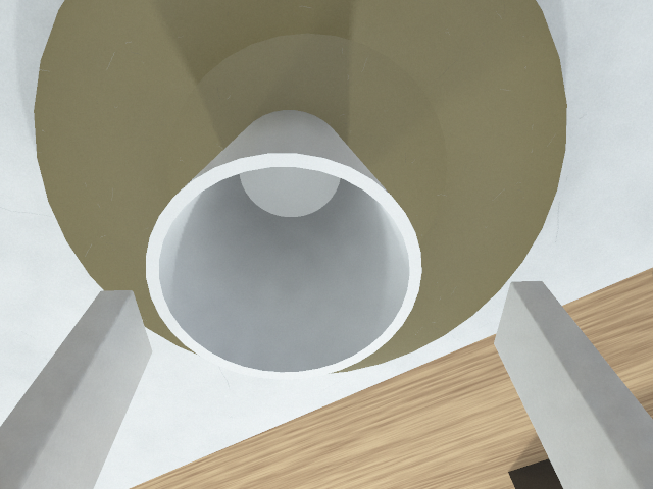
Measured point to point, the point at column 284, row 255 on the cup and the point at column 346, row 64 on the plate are 7 centimetres apart.
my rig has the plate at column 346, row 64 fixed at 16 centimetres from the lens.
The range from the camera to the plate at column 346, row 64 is 16 centimetres.
